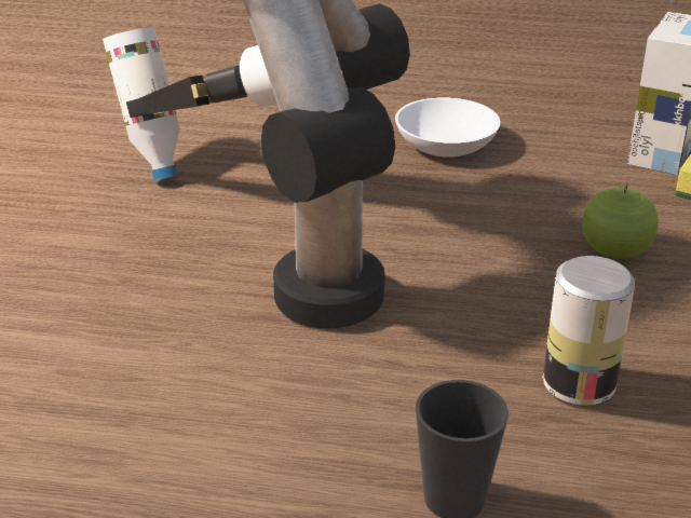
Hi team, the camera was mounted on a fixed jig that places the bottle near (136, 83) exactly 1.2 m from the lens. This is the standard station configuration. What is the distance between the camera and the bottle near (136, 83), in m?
1.2
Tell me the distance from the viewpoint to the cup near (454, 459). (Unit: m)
0.763
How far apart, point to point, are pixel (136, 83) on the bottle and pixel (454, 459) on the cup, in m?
0.637
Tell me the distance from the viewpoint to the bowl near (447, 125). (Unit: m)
1.362
